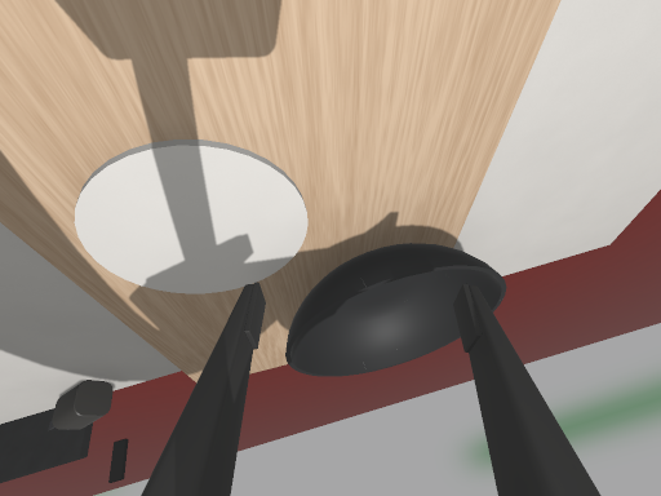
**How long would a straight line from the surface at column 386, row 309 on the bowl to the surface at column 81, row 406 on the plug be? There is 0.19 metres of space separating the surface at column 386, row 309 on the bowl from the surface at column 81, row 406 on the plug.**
0.19 metres

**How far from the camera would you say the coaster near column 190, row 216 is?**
0.12 metres

